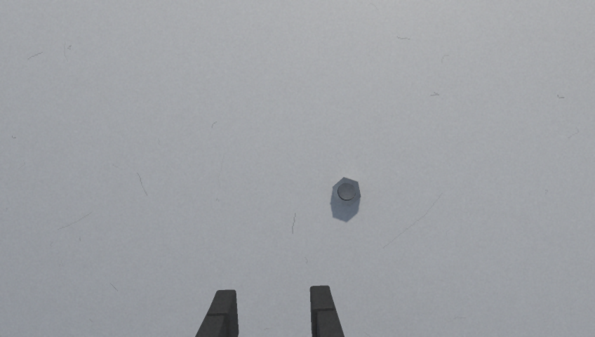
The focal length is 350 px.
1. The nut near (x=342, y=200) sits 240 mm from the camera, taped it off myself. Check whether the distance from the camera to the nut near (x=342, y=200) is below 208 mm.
No
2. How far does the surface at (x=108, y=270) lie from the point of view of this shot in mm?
281
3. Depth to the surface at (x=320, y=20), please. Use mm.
251
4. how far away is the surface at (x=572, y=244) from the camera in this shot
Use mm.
225
